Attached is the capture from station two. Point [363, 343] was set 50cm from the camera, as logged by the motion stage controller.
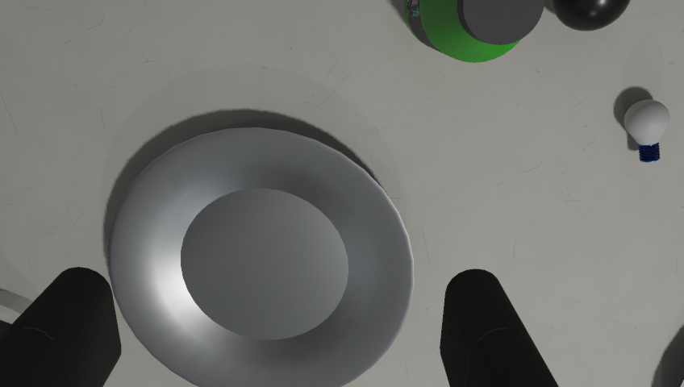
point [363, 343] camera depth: 50cm
